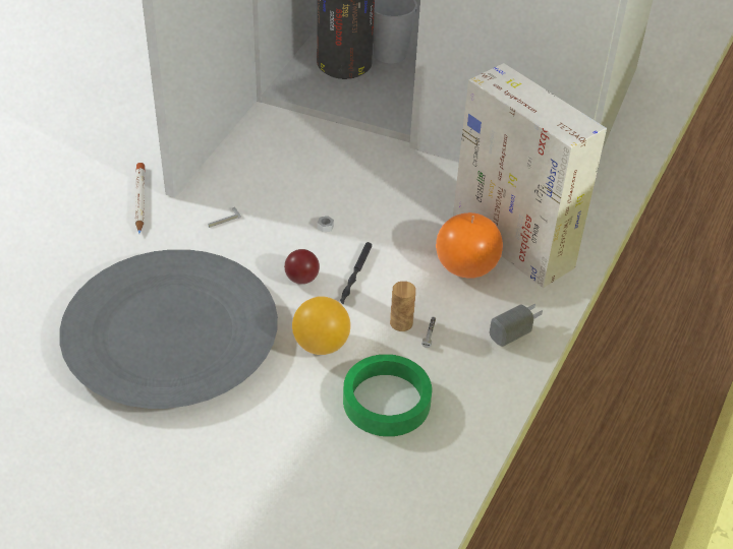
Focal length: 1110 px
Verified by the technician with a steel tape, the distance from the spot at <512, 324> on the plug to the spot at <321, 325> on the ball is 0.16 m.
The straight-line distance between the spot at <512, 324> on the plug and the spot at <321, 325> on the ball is 0.16 m.
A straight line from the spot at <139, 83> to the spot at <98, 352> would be 0.39 m long.
